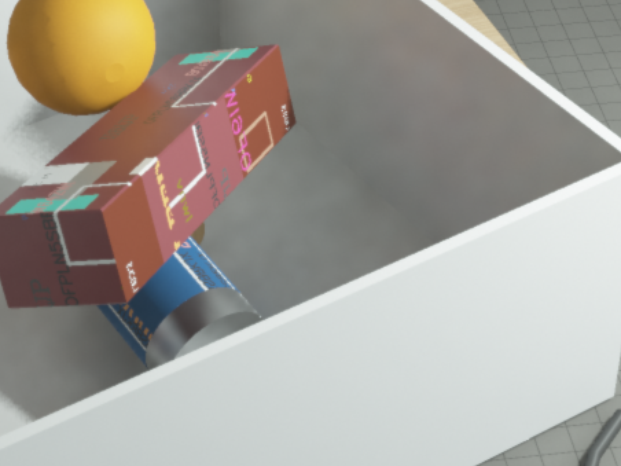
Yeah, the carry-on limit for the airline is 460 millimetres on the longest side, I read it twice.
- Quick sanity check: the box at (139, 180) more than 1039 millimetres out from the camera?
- No
